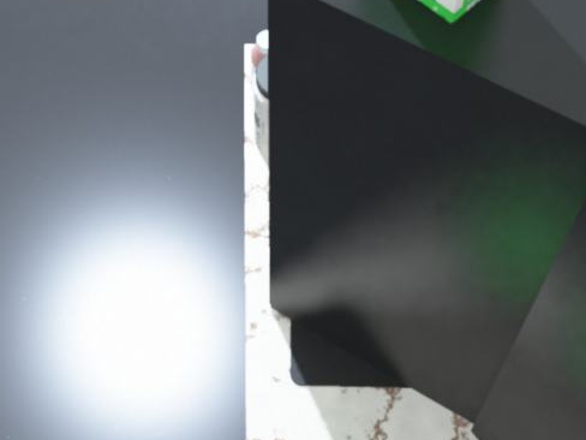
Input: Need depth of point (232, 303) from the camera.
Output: 2.196 m
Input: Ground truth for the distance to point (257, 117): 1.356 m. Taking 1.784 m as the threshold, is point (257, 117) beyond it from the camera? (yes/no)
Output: no
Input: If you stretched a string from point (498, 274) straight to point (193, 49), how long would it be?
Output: 1.677 m
